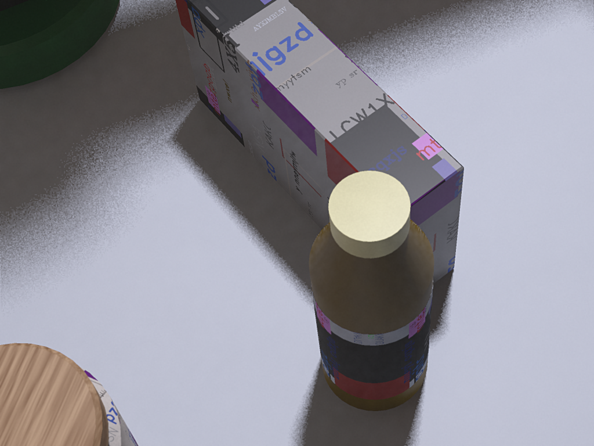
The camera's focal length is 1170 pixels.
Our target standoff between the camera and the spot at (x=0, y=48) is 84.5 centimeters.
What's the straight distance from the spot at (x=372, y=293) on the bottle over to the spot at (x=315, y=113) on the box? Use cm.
10.2 centimeters
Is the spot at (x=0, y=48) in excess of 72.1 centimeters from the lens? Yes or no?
No
